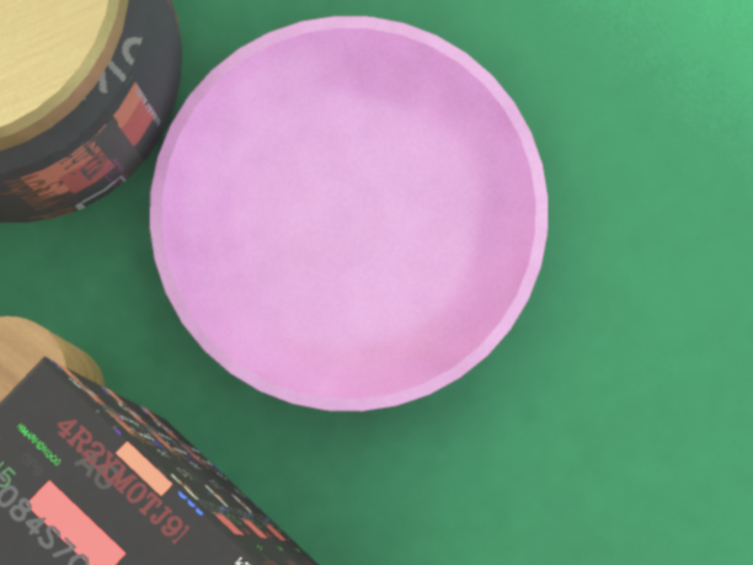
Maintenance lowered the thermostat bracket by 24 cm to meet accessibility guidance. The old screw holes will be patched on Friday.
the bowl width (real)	9.9 cm
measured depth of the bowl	58.3 cm
